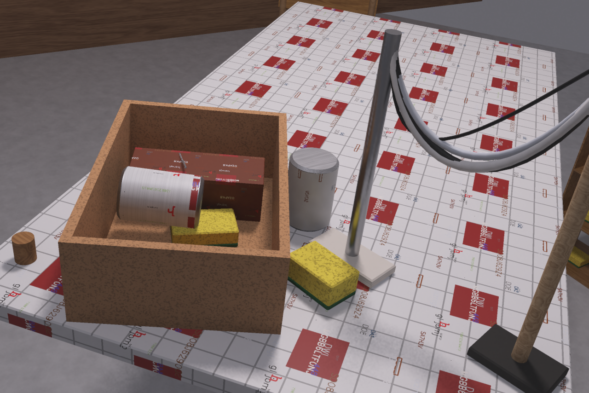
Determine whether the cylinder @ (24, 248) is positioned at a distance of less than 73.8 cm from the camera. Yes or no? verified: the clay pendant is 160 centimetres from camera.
no
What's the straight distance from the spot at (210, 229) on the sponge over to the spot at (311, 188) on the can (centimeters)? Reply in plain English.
The distance from the spot at (210, 229) on the sponge to the spot at (311, 188) on the can is 15.8 cm.
